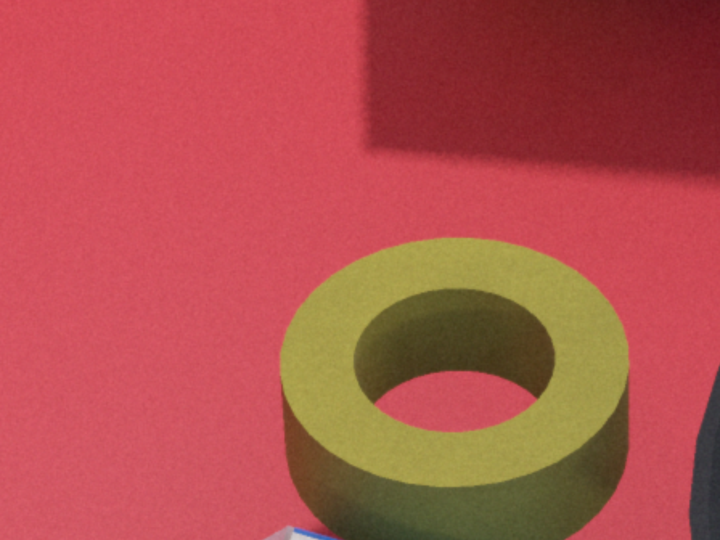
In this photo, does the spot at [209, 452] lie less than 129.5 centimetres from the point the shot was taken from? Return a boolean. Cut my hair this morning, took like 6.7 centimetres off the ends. True
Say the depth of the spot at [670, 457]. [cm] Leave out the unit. 86.6
